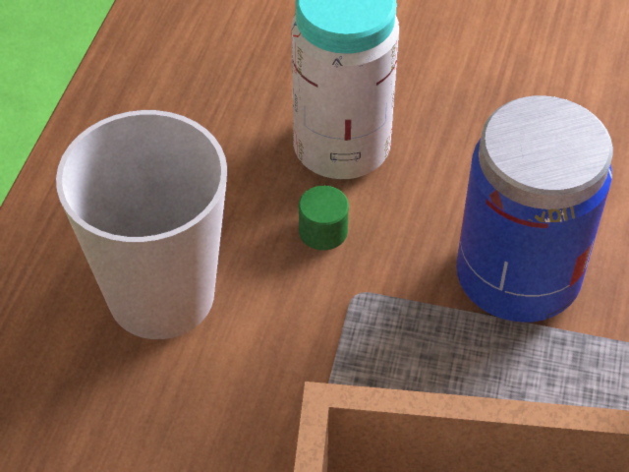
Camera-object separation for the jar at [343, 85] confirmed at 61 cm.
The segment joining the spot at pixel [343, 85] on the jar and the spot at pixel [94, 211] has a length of 12.7 cm.
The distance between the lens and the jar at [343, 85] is 61 cm.
